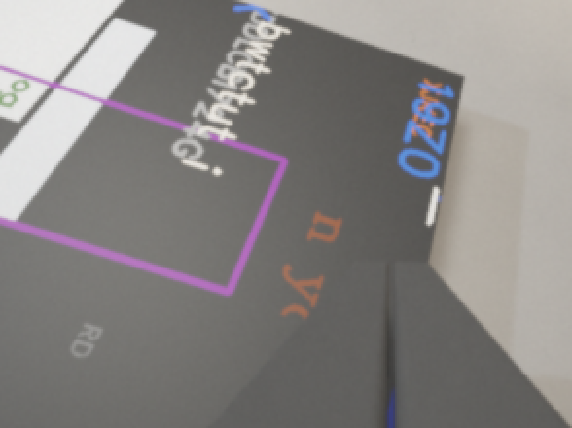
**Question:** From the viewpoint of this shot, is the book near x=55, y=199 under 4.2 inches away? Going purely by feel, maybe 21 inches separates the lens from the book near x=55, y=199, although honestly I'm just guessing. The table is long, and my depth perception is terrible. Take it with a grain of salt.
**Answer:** No

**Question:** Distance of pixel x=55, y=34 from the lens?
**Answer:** About 5.8 inches

